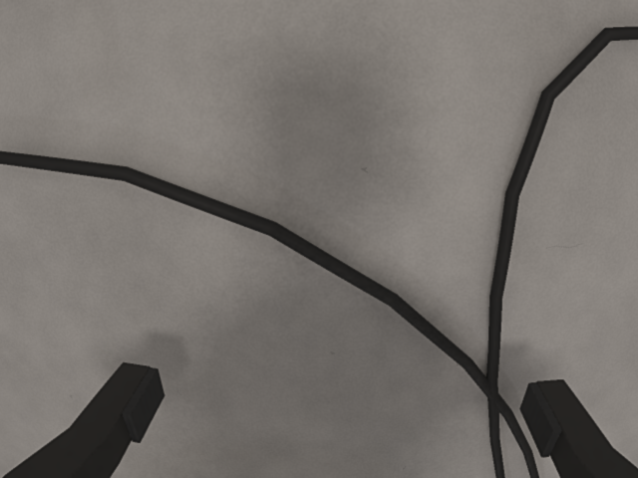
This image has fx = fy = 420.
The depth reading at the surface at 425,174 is 10 cm.
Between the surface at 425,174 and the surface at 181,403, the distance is 11 cm.
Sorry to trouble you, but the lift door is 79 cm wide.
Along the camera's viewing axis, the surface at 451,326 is 12 cm out.
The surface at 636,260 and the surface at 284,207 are 11 cm apart.
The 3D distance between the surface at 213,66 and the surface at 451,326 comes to 9 cm.
